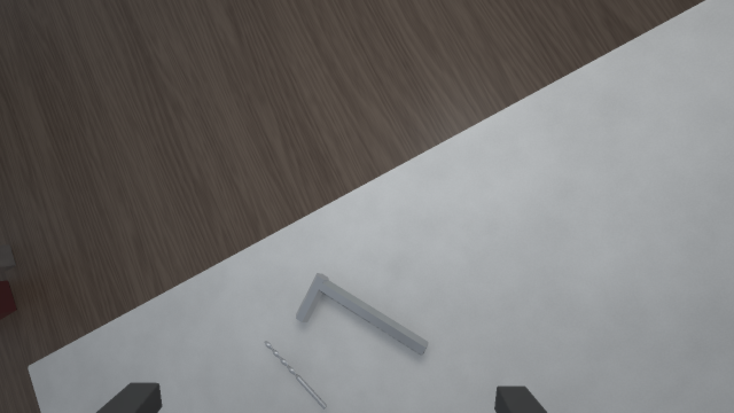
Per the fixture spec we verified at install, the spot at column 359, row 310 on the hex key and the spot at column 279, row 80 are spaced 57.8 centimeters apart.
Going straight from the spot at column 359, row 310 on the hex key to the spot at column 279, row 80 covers 57.8 centimeters.
